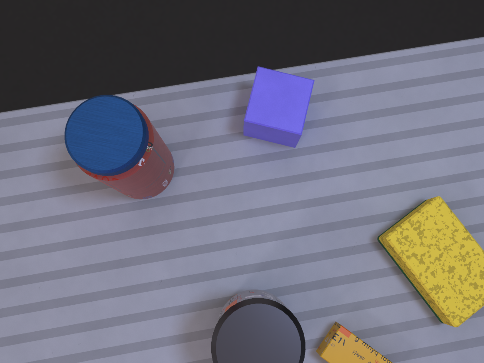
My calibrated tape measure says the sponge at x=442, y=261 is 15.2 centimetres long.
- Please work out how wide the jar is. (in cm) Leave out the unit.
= 8.9
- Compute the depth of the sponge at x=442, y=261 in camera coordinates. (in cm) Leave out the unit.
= 64.1
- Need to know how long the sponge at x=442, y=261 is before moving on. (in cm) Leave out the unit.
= 15.2
